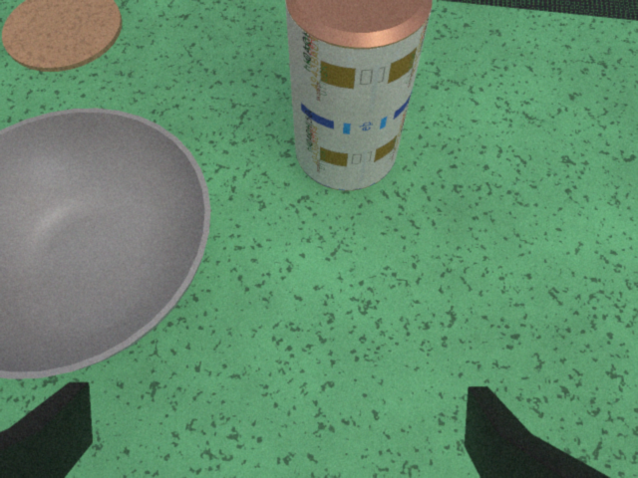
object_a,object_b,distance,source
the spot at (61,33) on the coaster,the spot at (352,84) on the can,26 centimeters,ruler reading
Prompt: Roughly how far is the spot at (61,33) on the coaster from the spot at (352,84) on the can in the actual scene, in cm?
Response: 26 cm

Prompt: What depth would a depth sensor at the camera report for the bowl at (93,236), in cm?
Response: about 29.1 cm

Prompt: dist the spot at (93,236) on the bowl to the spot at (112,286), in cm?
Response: about 3.5 cm

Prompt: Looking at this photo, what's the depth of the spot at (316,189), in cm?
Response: about 31 cm

